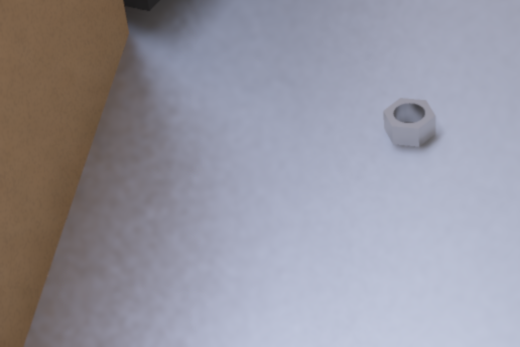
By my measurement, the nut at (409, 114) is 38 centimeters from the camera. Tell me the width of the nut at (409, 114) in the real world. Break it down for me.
Depth = 38.0 cm (given)
Edge pixels: (384, 122), (434, 122)
Span in the image = 434 - 384 = 50 px
Focal length: about 1370 px
True span = depth * span in the image / focal length = 38.0 * 50 / 1370 = 1.4 cm
